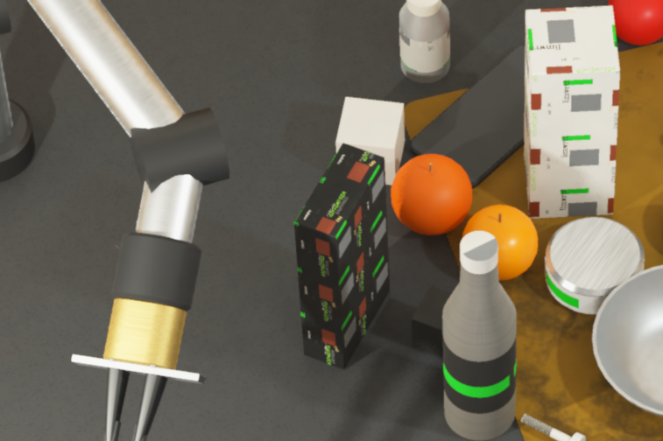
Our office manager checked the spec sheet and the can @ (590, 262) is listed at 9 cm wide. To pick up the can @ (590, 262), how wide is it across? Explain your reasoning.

Real size = 9.0 cm (from the question)
Answer: 9.0 cm
